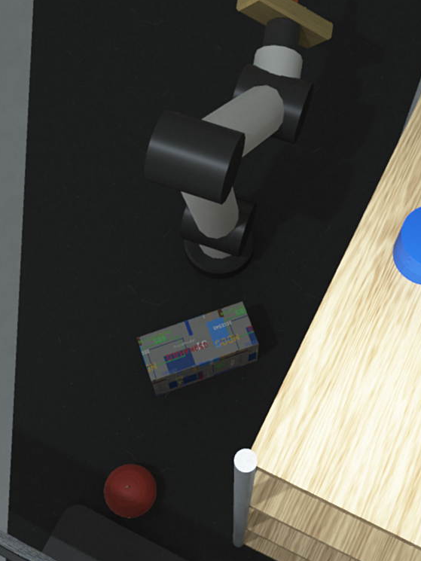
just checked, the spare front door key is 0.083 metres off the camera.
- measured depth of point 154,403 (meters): 1.43
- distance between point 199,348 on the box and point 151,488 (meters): 0.21
